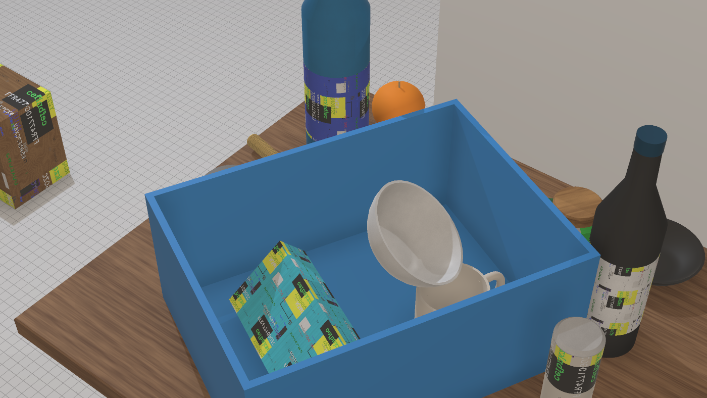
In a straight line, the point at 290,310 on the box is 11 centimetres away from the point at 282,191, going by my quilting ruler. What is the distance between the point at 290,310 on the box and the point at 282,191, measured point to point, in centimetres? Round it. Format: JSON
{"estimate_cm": 11}

